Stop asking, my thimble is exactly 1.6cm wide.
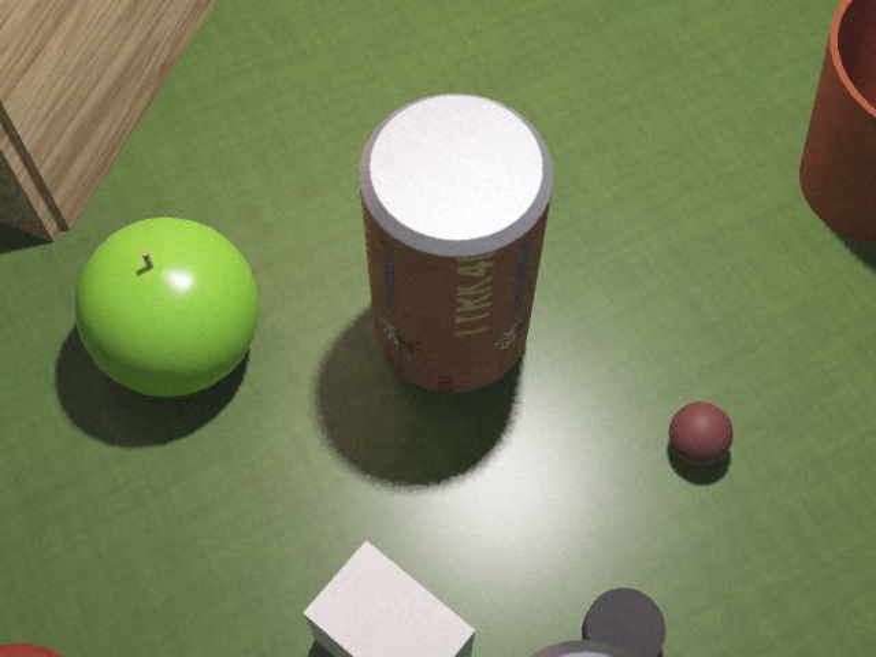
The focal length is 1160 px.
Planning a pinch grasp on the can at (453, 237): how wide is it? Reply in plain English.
The can at (453, 237): about 6.2cm.

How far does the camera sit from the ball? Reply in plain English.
Roughly 45.3cm.

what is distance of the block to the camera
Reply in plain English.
I'd say 40.1cm.

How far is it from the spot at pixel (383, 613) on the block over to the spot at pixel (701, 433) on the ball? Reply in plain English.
roughly 14.4cm

